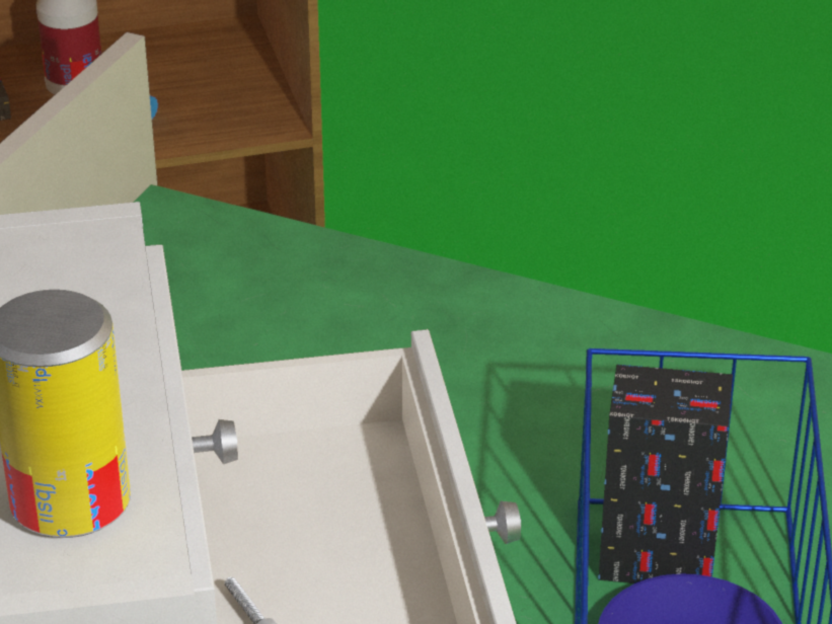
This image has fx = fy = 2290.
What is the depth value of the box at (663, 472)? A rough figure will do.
181 cm
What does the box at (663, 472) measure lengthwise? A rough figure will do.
18 cm
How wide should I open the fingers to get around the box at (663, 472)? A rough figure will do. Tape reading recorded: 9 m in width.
Roughly 9 cm. The 9 m figure must have the wrong number or unit.
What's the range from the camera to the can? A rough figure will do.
117 cm
